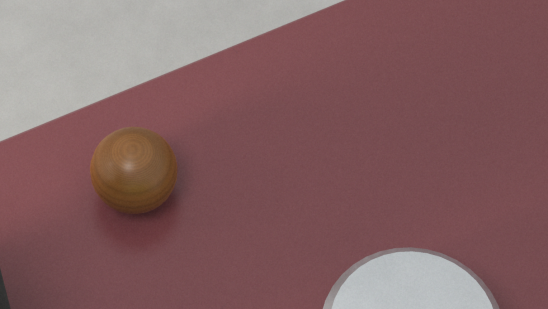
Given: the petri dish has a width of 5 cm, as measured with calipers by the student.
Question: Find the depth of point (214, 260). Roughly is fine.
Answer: Approximately 83 cm.

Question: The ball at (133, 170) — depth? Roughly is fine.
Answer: Approximately 80 cm.

